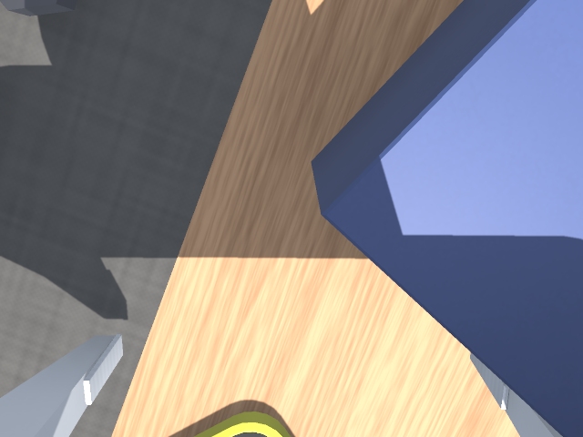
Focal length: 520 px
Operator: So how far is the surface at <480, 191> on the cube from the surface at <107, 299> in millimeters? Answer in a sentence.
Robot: My estimate is 107 mm.
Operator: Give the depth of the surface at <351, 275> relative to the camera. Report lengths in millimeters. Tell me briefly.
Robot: Depth: 142 mm.
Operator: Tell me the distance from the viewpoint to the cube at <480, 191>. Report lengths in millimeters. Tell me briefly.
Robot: 76 mm from the camera.
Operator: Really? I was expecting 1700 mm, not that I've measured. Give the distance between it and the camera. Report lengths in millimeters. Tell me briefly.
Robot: 76 mm or so.
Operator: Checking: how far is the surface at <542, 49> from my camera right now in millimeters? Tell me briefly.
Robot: Around 71 mm.
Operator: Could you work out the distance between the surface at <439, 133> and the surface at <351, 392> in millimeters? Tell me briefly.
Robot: Around 99 mm.
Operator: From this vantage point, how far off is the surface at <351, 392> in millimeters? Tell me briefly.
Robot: Looks like 151 mm.
